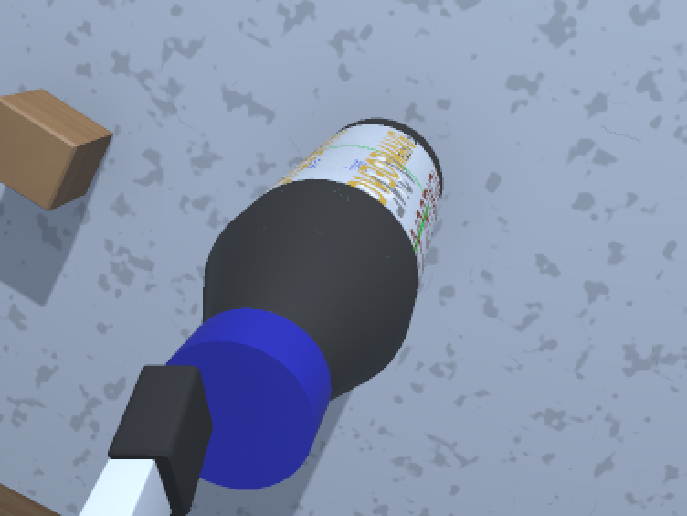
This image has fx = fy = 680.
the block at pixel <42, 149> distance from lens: 27 cm
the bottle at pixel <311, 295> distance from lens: 14 cm
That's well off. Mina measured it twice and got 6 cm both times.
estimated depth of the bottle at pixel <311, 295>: 6 cm
